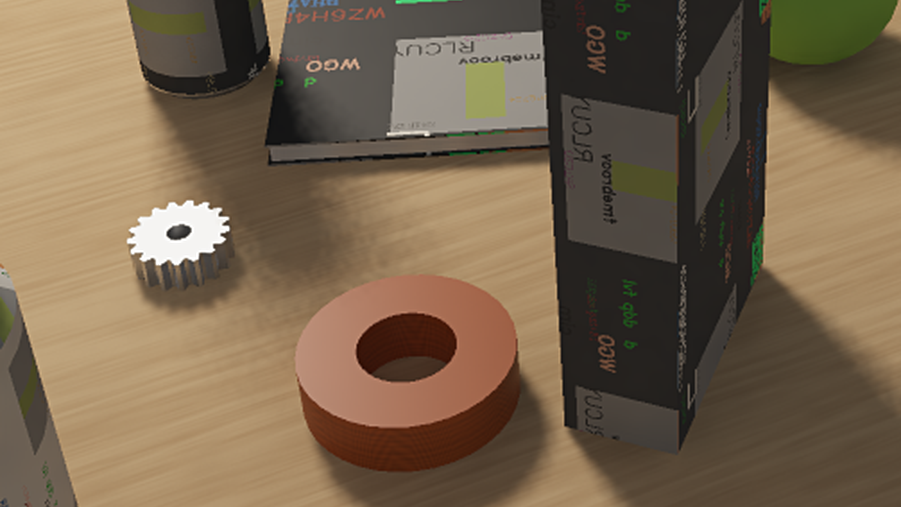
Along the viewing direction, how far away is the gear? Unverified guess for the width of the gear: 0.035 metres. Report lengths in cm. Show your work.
Actual size ≈ 3.5 cm
Edges: (131, 258), (230, 234)
Apparent size = sqrt((230 - 131)^2 + (258 - 234)^2) = 102 px
Focal length ≈ 1690 px
Depth = focal length * actual size / apparent size = 1690 * 3.5 / 102 = 58.0 cm
